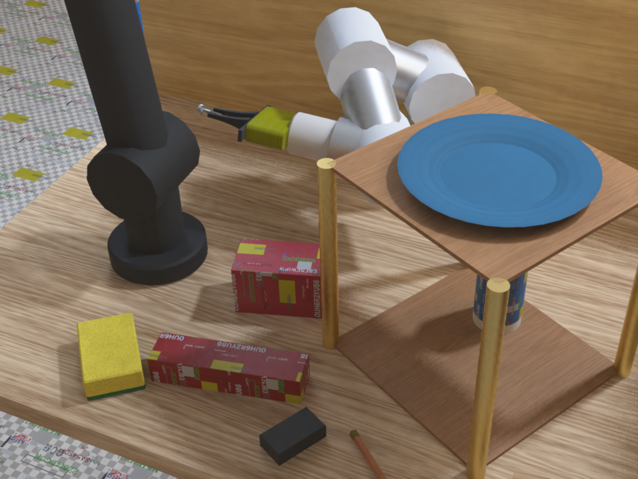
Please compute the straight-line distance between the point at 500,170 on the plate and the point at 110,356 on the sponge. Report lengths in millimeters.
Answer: About 526 millimeters.
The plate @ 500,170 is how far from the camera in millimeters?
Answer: About 1030 millimeters.
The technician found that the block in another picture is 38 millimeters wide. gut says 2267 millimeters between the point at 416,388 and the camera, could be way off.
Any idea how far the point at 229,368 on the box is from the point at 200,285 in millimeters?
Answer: About 212 millimeters.
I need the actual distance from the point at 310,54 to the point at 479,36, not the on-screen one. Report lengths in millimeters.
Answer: About 295 millimeters.
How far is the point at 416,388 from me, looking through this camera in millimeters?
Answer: About 1160 millimeters.
